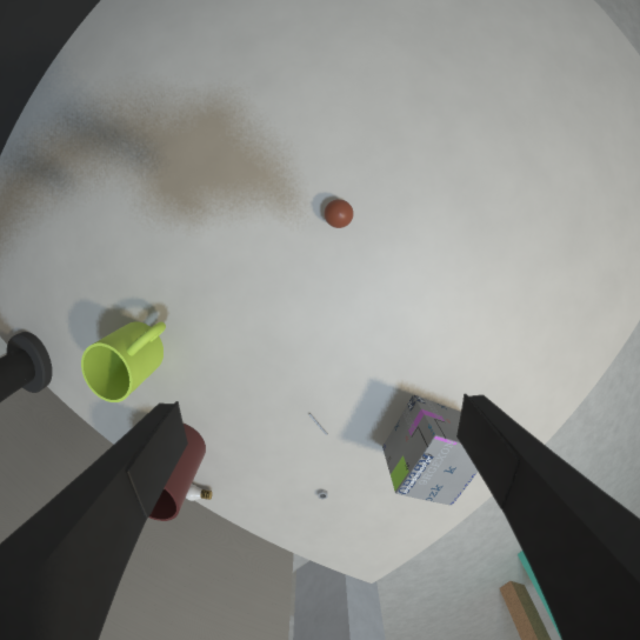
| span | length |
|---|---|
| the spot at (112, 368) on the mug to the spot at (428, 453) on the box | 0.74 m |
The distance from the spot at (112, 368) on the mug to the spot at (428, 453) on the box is 0.74 m.
